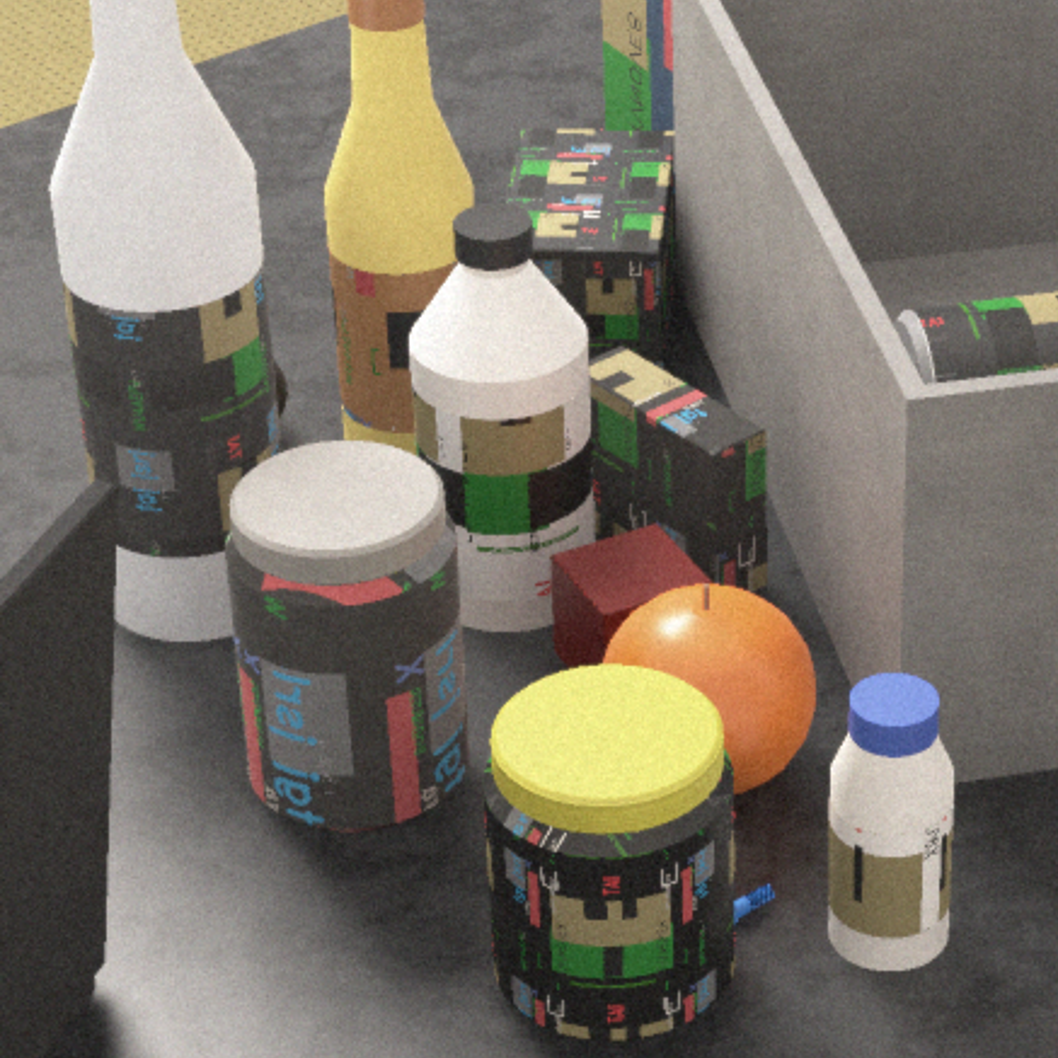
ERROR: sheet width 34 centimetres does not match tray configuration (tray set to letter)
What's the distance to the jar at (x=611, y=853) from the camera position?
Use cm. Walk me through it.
Real span ≈ 8.1 cm
Edge pixels: (488, 855), (732, 850)
Span in the image = √((732 − 488)² + (855 − 850)²) = 244 px
Focal length ≈ 3280 px
Depth = focal length × real span / span in the image = 3280 × 8.1 / 244 = 108.9 cm
